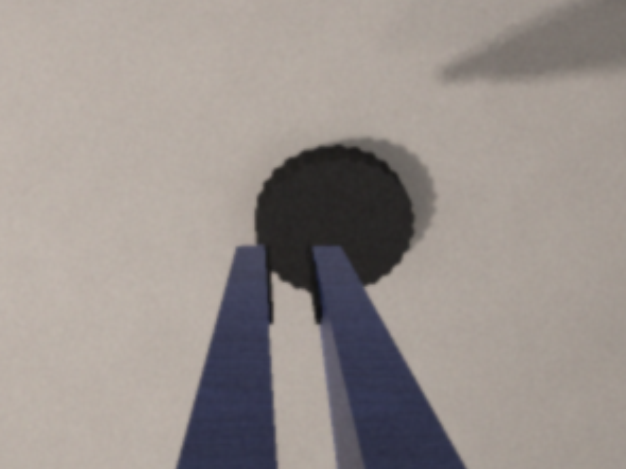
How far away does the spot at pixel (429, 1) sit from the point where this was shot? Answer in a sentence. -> The spot at pixel (429, 1) sits about 208 mm away.
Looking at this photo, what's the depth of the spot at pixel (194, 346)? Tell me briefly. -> Depth: 276 mm.
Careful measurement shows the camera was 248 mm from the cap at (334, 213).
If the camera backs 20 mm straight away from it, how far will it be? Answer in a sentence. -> It works out to 268 mm.
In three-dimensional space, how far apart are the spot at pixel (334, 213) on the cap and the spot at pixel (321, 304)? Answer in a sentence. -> I get 103 mm.
